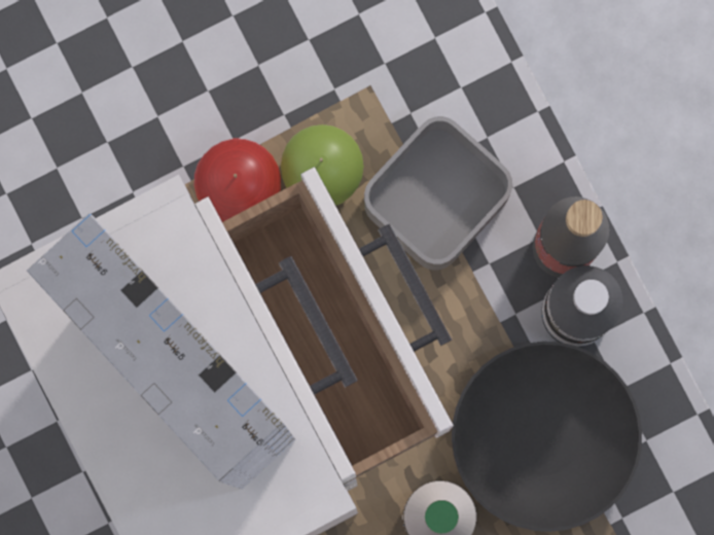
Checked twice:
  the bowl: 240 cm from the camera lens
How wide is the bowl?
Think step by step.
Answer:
Depth = 240.0 cm (as stated)
Opposite edges: (452, 436), (641, 436)
Size in pixels = 641 - 452 = 189 px
Focal length ~ 2540 px
Physical size = depth * size in pixels / focal length = 240.0 * 189 / 2540 = 17.9 cm
